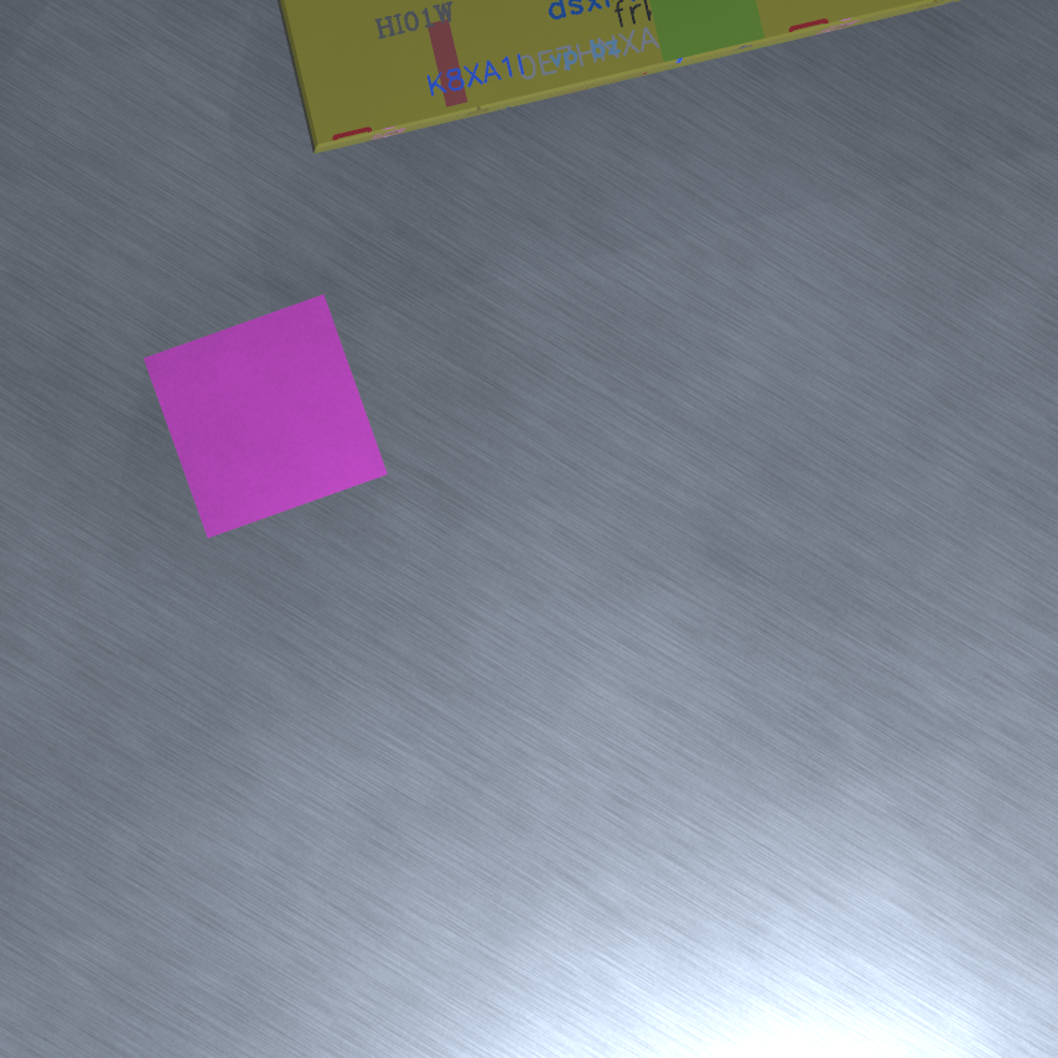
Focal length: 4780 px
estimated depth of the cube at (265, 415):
103.8 cm
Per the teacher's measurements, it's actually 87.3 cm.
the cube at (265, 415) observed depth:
87.3 cm
